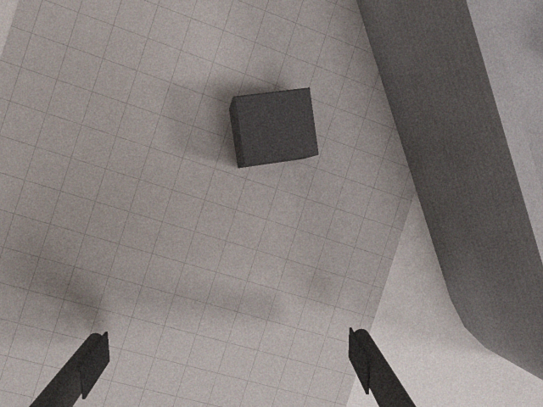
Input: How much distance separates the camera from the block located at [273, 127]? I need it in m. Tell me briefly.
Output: I'd say 0.157 meters.
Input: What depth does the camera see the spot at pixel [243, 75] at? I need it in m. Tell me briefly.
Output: Approximately 0.18 meters.
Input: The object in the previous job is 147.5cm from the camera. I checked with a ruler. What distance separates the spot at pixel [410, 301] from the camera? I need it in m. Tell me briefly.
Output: 0.202 meters, roughly.
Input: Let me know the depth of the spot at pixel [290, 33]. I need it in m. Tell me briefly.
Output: The depth is 0.183 meters.
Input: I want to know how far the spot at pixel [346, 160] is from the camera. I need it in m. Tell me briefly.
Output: Depth: 0.191 meters.
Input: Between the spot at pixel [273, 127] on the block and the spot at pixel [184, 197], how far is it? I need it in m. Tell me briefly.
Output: ~0.055 meters
